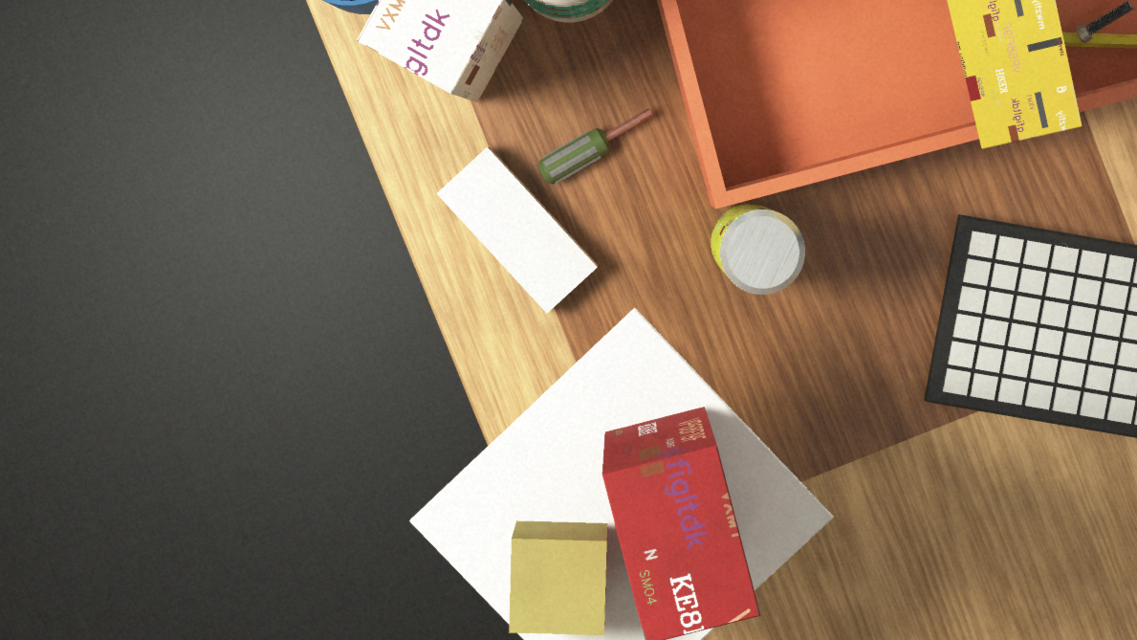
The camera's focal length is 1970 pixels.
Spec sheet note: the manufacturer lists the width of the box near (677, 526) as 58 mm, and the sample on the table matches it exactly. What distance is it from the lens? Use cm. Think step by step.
Physical size ~ 5.8 cm (given)
Endpoints: (618, 540), (732, 510)
Size in the image = sqrt((732 - 618)**2 + (540 - 510)**2) = 118 px
Distance = focal length * physical size / size in the image = 1970 * 5.8 / 118 = 96.8 cm
